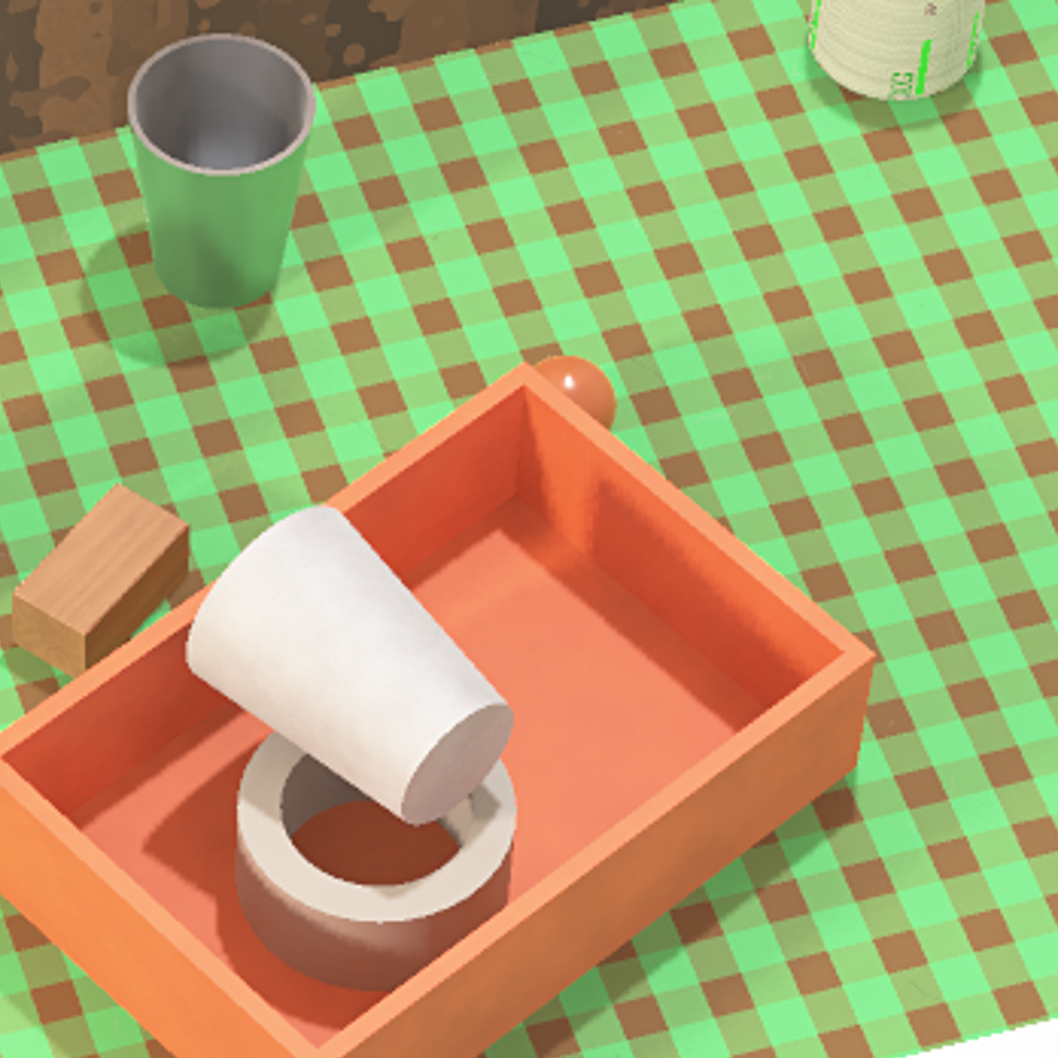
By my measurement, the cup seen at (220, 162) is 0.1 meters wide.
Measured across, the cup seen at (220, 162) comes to 0.1 meters.
